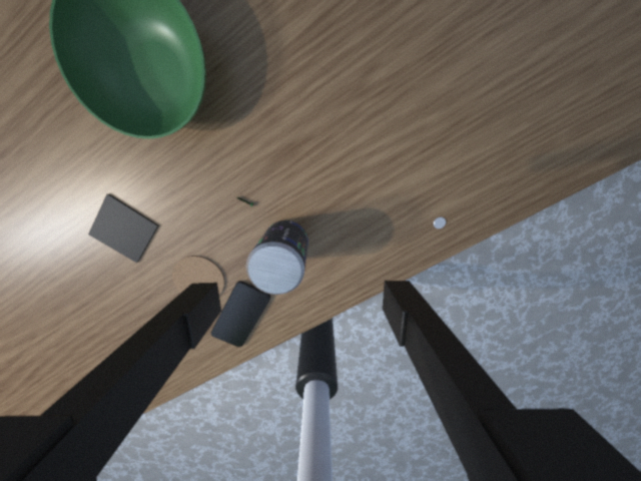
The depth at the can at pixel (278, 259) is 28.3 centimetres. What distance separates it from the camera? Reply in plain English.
The depth is 28.3 centimetres.
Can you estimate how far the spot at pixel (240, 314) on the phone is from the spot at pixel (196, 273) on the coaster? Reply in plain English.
It comes to 10.9 centimetres.
